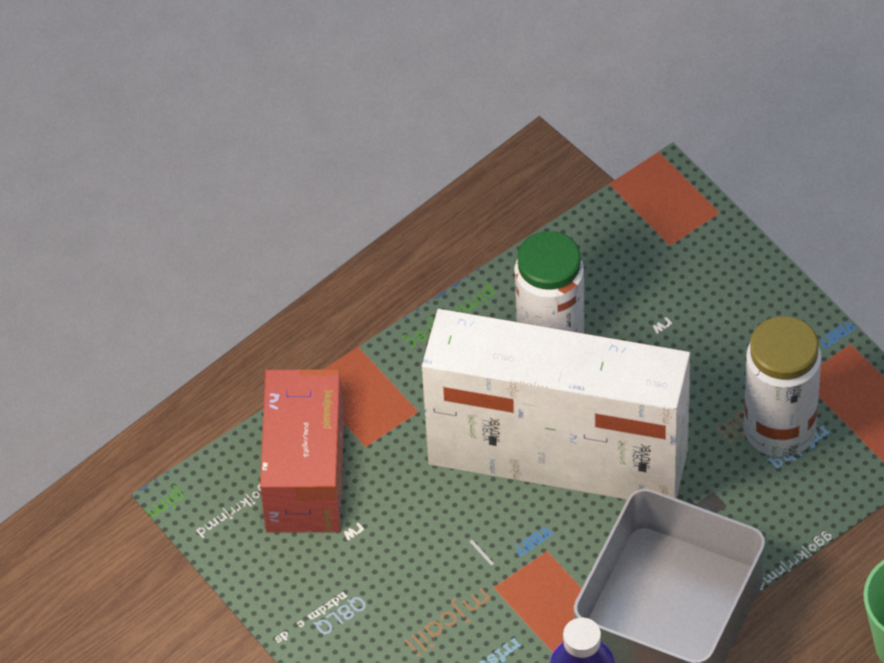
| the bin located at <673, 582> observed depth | 3.87 meters |
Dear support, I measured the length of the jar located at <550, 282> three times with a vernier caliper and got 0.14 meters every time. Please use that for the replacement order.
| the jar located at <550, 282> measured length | 0.14 meters |
